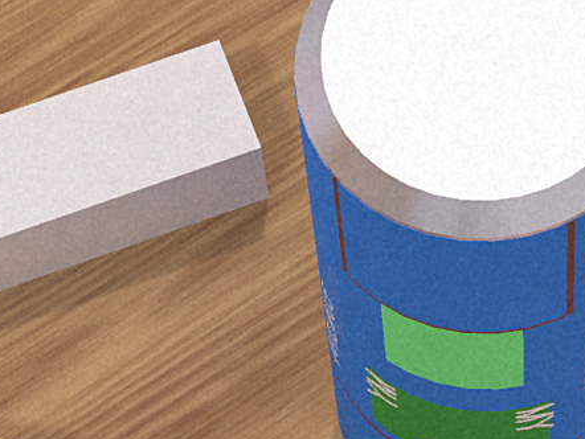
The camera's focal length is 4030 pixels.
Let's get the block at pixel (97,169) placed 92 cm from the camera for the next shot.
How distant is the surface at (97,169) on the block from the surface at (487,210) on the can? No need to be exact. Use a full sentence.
The surface at (487,210) on the can and the surface at (97,169) on the block are 14 cm apart.
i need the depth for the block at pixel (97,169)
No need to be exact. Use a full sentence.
Measured from the camera, the block at pixel (97,169) is 68 cm away.
